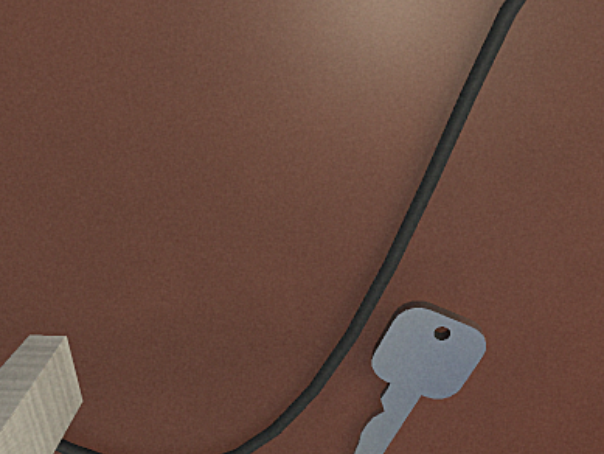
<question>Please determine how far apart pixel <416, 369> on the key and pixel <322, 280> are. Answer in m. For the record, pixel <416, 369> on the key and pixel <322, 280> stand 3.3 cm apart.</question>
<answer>0.033m.</answer>
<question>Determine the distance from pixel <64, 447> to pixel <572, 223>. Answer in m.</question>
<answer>Approx. 0.146m.</answer>
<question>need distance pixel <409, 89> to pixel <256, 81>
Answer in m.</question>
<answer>Approx. 0.031m.</answer>
